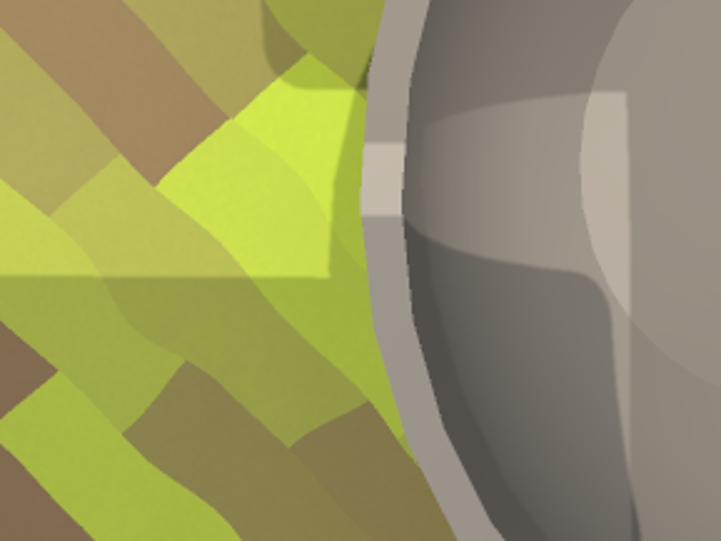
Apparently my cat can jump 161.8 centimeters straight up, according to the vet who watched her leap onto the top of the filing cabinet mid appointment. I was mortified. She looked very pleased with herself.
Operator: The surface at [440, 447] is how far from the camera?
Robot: 8.3 centimeters
